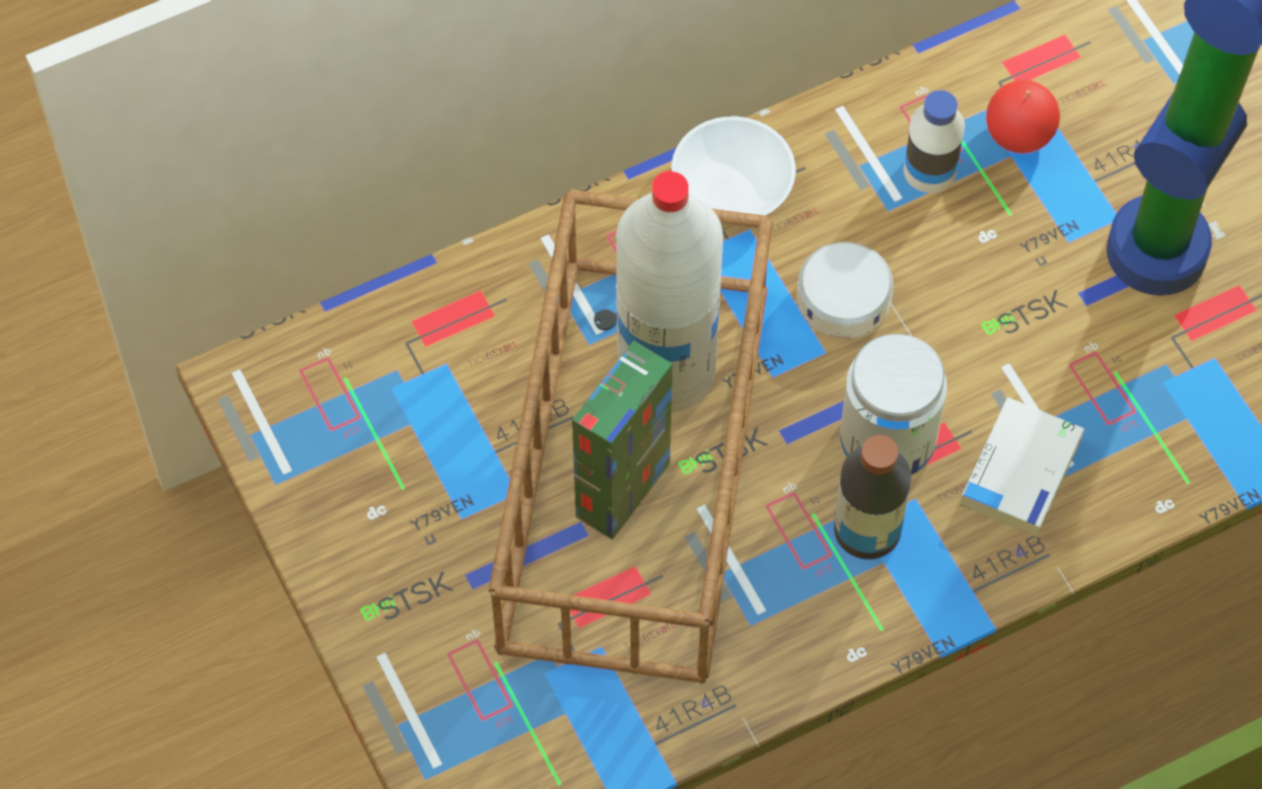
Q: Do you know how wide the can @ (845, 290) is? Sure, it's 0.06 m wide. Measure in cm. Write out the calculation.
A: Actual size ≈ 6.0 cm (as stated)
No estimate is needed, so the answer is 6.0 cm.
